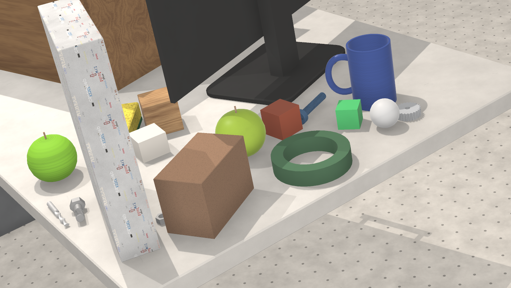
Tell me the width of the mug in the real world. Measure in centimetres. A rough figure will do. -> about 10 centimeters
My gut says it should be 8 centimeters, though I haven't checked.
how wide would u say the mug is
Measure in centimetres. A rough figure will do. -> about 10 centimeters
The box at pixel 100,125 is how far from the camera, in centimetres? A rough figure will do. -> about 102 centimeters
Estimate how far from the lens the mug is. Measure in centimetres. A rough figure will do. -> about 131 centimeters
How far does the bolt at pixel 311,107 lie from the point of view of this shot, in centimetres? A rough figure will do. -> about 136 centimeters
